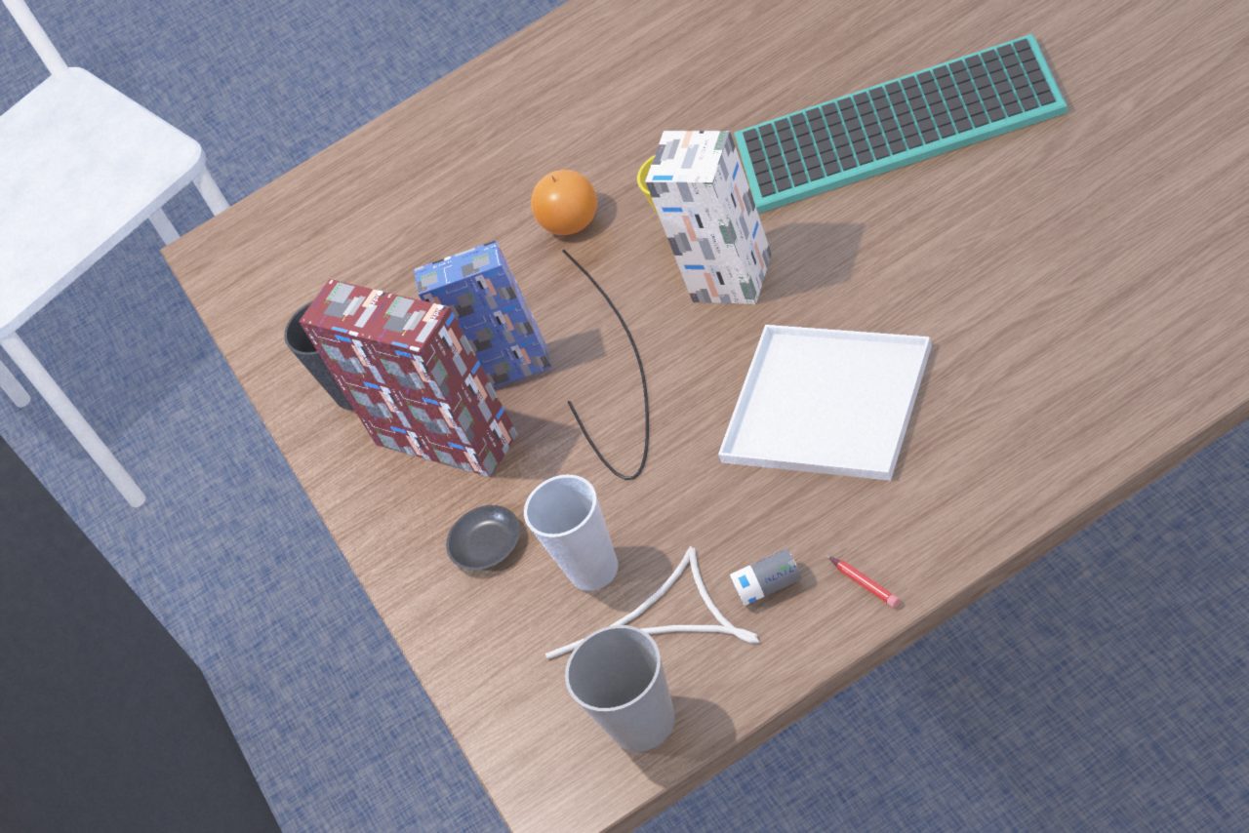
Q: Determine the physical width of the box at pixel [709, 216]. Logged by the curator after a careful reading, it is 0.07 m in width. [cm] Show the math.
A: Actual size = 7.0 cm (as stated)
There's nothing to calculate: the width is 7.0 cm.
